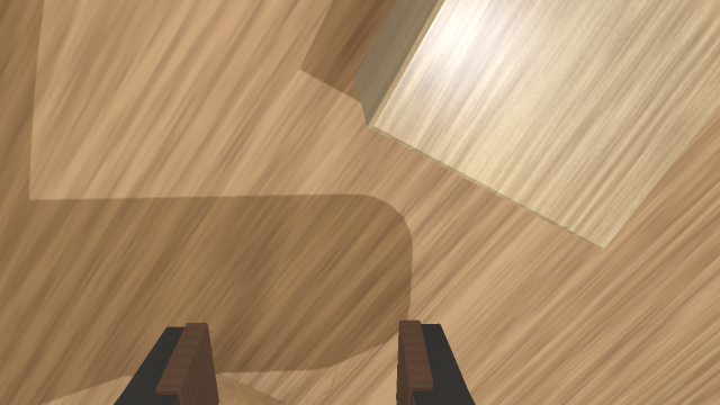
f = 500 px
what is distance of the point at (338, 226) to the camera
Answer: 17.6 centimeters
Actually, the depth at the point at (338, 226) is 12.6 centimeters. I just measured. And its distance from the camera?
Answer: 12.6 centimeters
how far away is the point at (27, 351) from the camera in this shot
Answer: 13.6 centimeters
